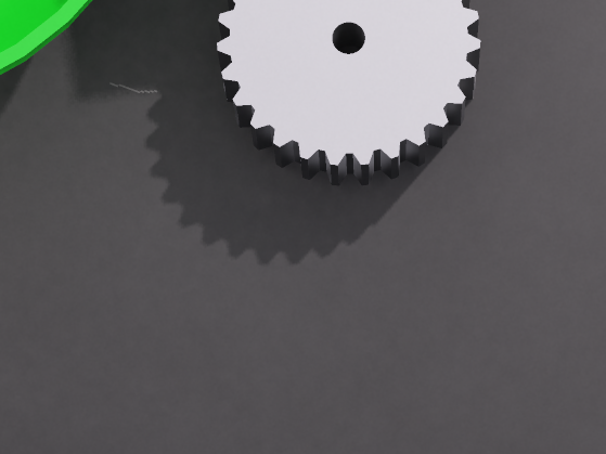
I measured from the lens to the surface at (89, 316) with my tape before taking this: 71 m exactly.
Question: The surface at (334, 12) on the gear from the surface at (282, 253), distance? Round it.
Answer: 5cm.

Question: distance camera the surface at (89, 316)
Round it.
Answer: That 71 m doesn't fit this picture. I'd estimate 71cm.

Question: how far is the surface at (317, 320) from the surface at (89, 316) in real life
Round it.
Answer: 5cm.

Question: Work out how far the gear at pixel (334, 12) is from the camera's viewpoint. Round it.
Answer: 71cm.

